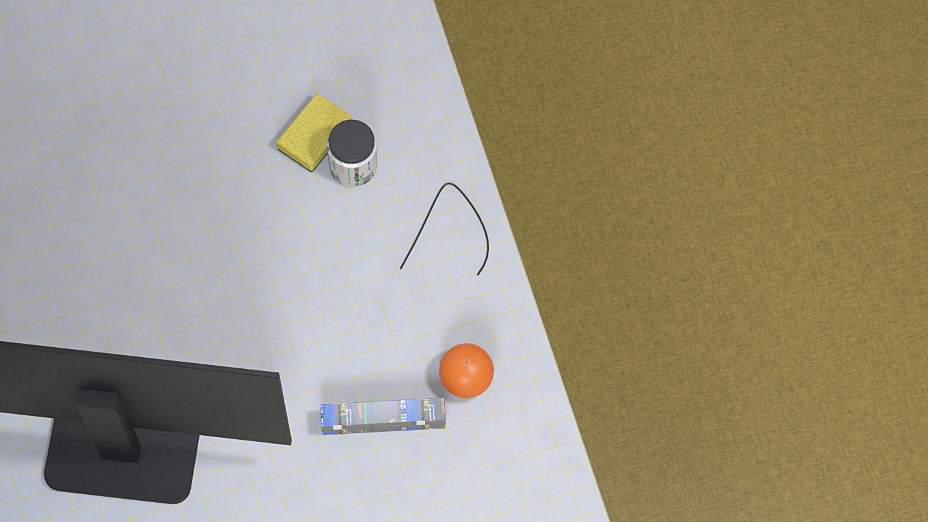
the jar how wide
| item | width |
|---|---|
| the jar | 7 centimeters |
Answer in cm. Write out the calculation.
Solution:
Physical span: about 7.0 cm (as stated)
So the width is 7.0 cm.
